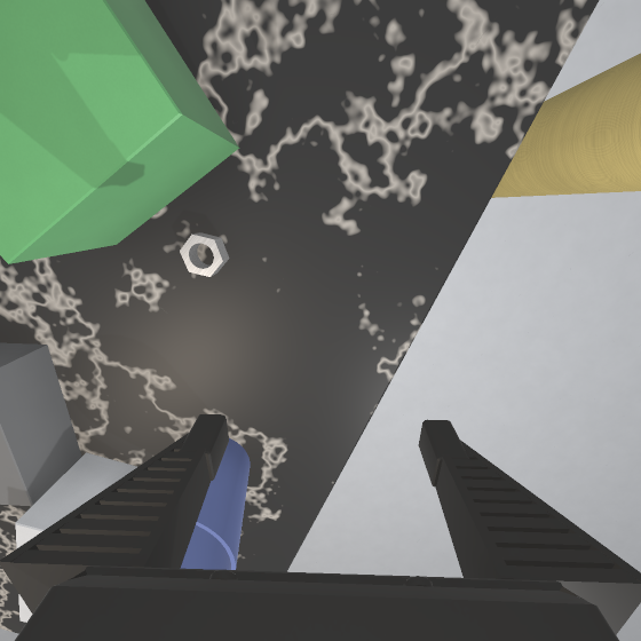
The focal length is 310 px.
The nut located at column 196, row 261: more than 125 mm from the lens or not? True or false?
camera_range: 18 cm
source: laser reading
true
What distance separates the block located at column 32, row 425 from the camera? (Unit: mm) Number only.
201
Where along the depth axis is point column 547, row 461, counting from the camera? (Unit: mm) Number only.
943
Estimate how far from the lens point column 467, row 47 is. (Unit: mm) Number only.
145
